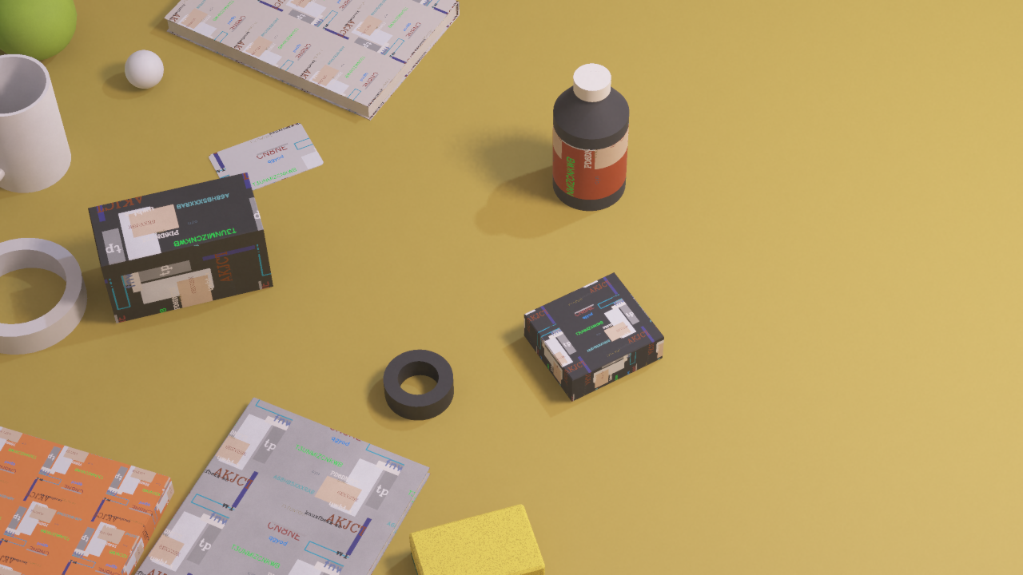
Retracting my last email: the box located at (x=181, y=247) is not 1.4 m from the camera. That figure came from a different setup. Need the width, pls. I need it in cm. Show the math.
Distance ≈ 158.5 cm
Opposite edges: (101, 265), (262, 228)
Size in pixels = √((262 - 101)² + (265 - 228)²) = 165 px
Focal length ≈ 2030 px
Physical size = distance · size in pixels / focal length = 158.5 · 165 / 2030 = 12.9 cm
